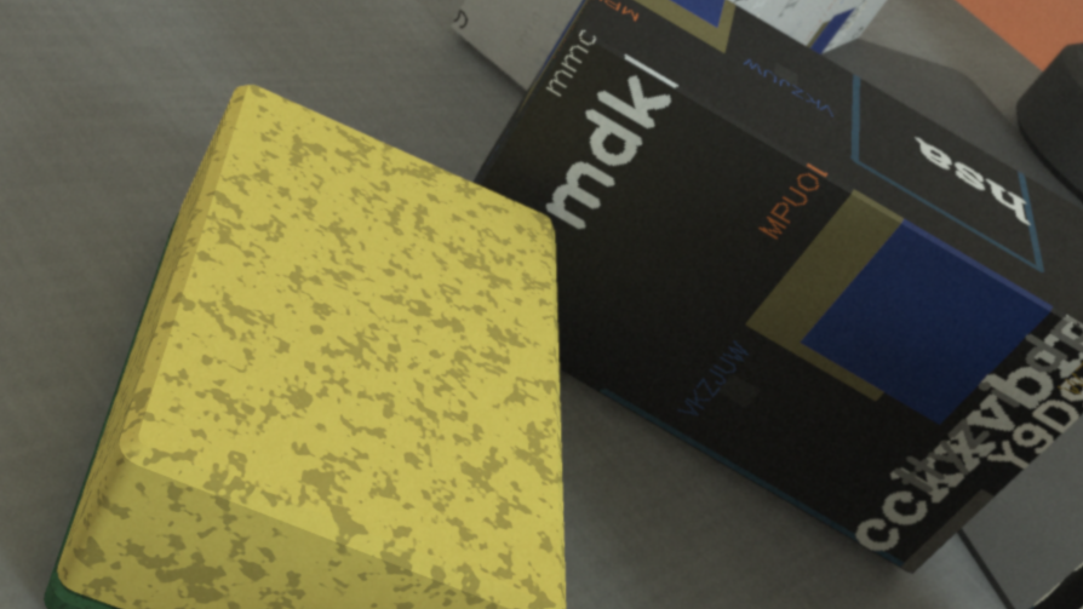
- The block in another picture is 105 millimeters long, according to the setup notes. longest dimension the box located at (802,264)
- 128 millimeters.
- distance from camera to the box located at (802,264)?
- 291 millimeters.
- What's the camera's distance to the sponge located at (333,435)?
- 215 millimeters.
